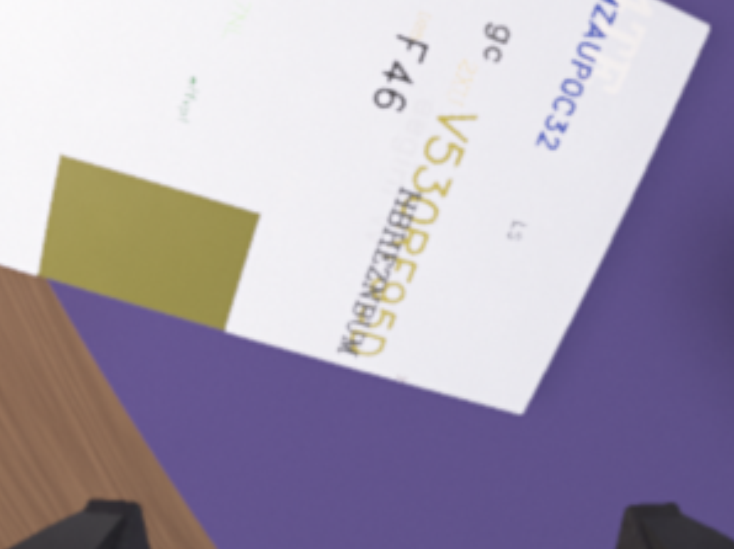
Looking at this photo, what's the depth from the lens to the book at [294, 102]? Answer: 0.249 metres
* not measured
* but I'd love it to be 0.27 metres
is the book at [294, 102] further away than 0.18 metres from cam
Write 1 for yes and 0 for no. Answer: 1
